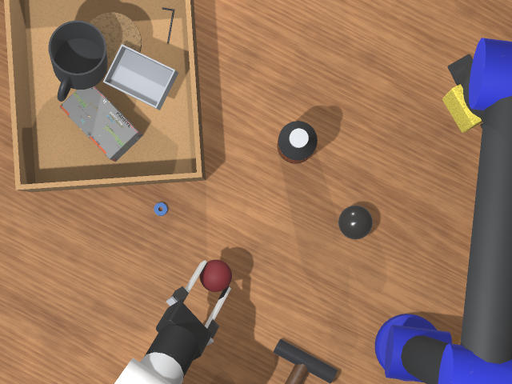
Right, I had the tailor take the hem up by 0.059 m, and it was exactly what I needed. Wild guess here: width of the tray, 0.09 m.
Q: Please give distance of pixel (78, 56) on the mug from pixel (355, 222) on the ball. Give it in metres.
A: 0.54 m
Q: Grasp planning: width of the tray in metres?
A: 0.07 m
